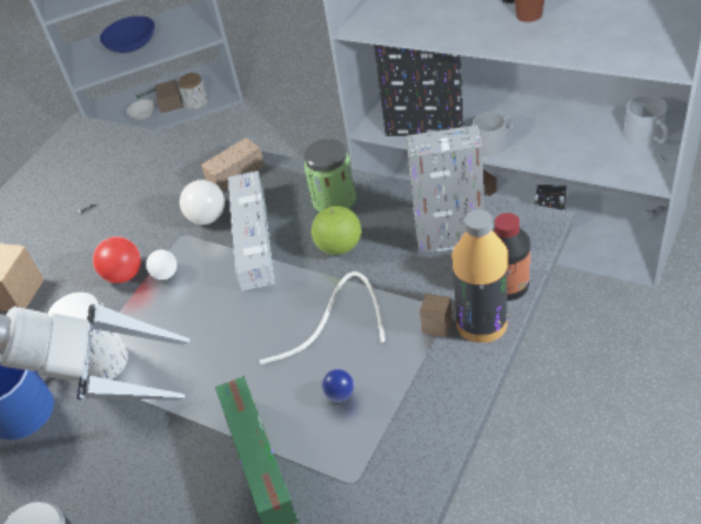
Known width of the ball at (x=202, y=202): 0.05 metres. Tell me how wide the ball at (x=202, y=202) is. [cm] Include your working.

Actual size ≈ 5.0 cm (from the question)
No estimate is needed, so the answer is 5.0 cm.
